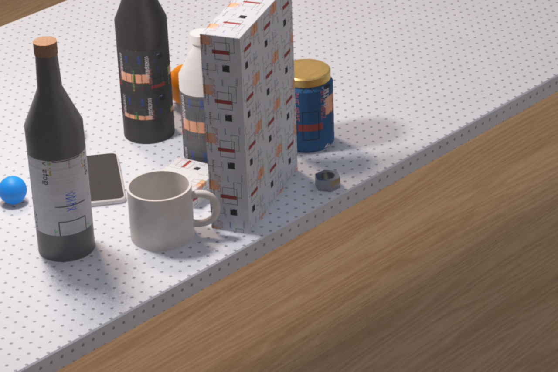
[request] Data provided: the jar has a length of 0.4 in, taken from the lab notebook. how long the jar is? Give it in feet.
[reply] It looks closer to 0.4 ft, so I'd double-check that 0.4 in.
